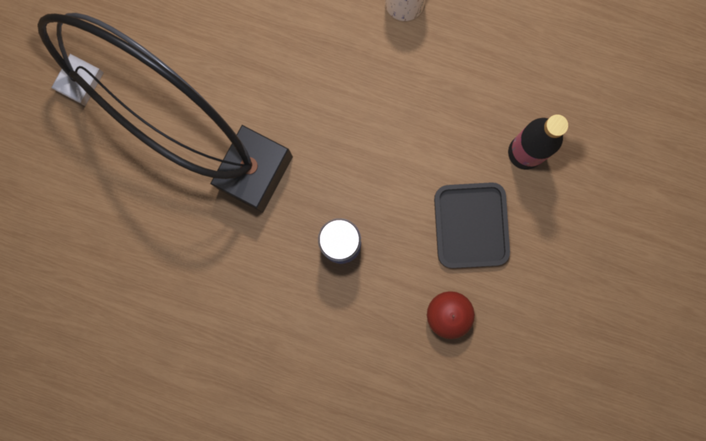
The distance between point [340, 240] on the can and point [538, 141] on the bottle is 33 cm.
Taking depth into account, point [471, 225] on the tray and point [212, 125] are 47 cm apart.
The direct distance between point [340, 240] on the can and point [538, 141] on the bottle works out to 33 cm.
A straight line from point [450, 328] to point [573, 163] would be 35 cm long.
